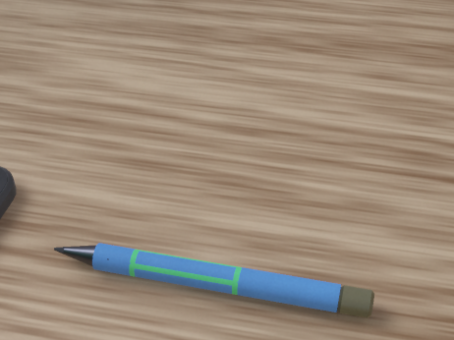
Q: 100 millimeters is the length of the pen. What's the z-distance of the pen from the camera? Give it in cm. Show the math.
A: Physical span ≈ 10.0 cm (as stated)
Edges: (54, 249), (372, 304)
Span in pixels = √((372 - 54)² + (304 - 249)²) = 323 px
Focal length ≈ 830 px
Distance = focal length × physical span / span in pixels = 830 × 10.0 / 323 = 25.7 cm
